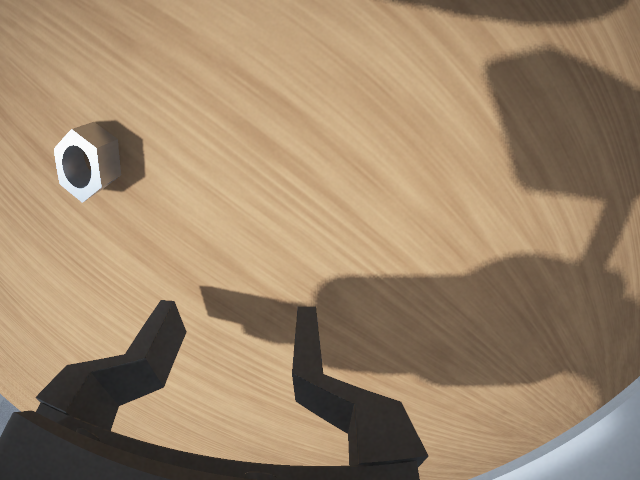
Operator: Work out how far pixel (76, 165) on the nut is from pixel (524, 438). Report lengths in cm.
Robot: 34
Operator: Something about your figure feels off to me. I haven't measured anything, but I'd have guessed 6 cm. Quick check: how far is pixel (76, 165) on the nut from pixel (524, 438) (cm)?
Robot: 34
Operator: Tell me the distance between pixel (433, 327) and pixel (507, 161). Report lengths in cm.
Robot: 6
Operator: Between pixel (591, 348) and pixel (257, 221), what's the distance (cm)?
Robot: 19
